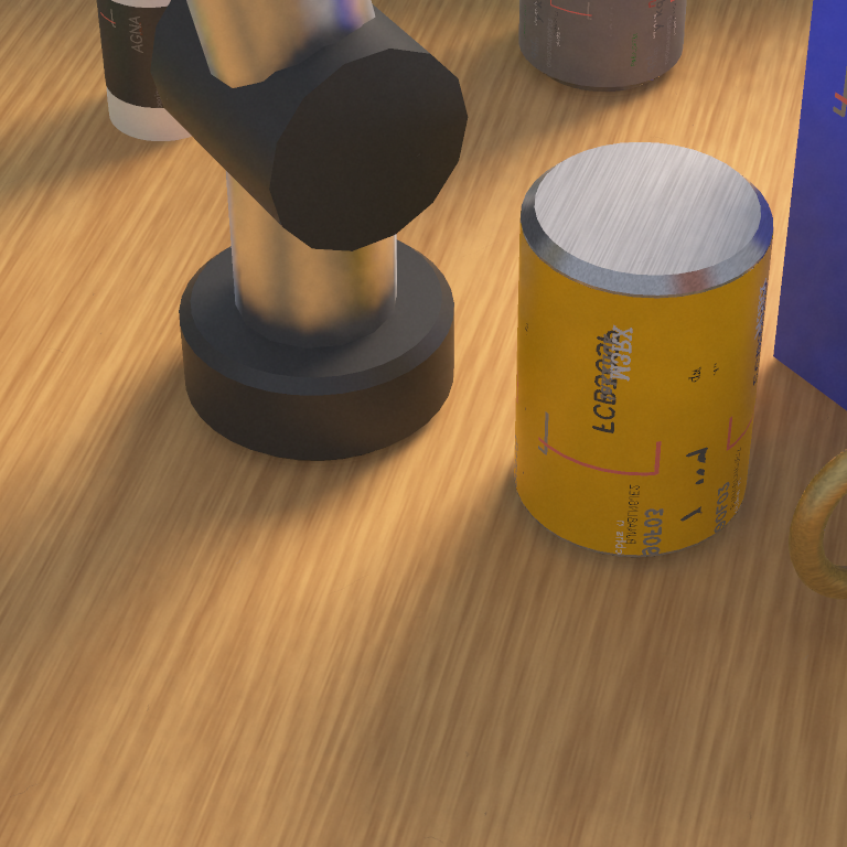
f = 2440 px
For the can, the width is 0.072 m.
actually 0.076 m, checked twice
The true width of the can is 0.076 m.
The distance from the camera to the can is 0.733 m.
